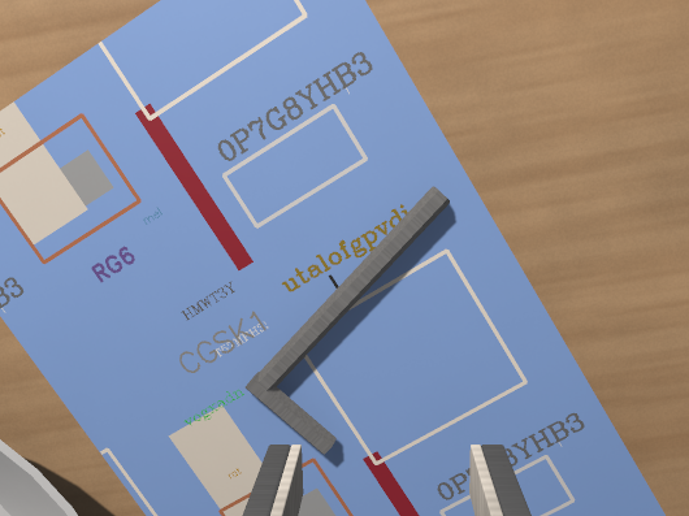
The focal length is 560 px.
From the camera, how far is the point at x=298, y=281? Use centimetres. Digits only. 16.6
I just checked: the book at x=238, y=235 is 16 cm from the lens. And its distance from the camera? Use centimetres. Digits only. 16
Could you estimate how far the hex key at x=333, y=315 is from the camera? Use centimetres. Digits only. 15.6
